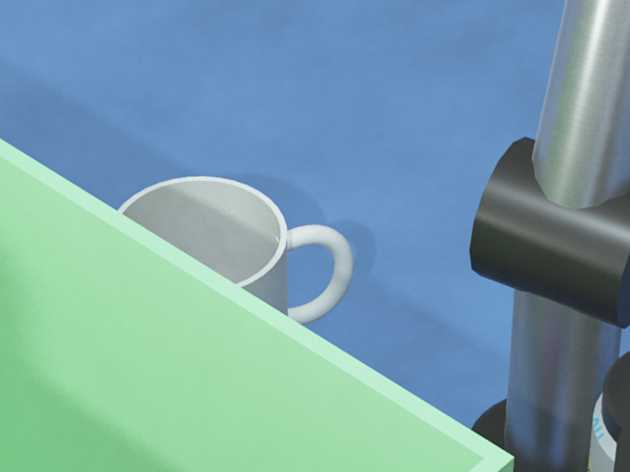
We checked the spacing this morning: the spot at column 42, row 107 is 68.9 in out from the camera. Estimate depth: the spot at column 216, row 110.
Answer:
68.8 in.
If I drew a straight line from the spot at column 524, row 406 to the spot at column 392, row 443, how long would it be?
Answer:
8.8 in.
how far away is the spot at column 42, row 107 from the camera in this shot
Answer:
68.9 in.
